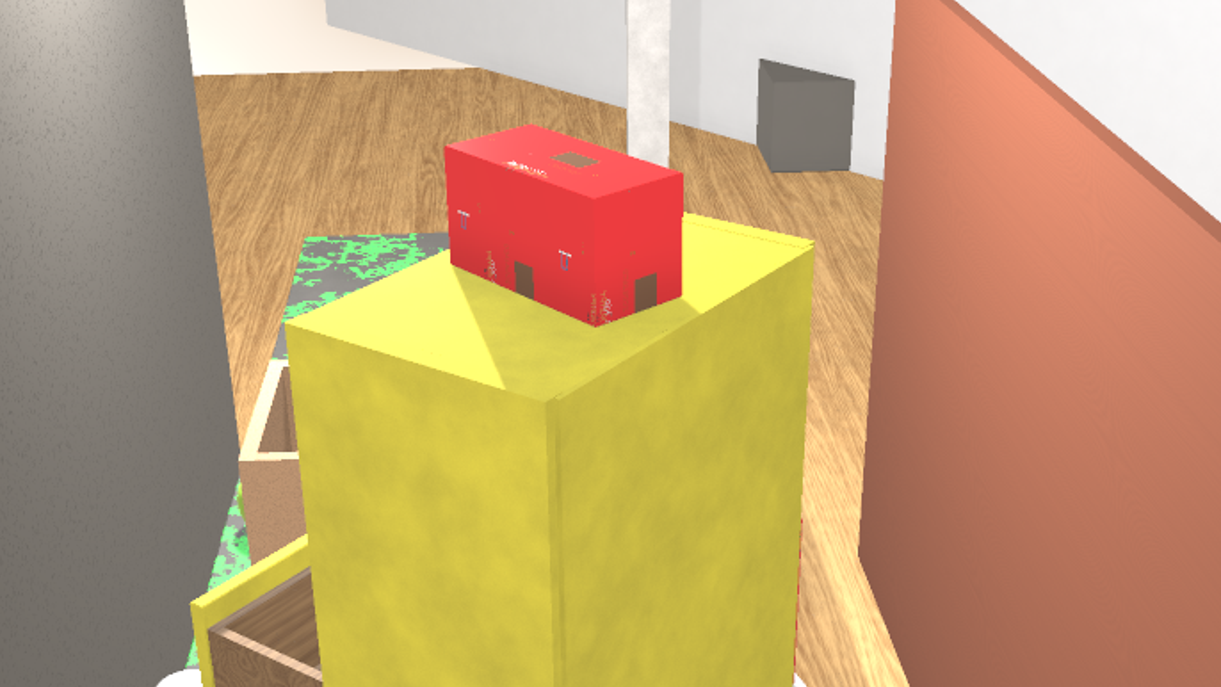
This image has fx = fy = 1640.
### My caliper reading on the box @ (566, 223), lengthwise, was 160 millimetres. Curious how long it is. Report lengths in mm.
It's 160 millimetres.

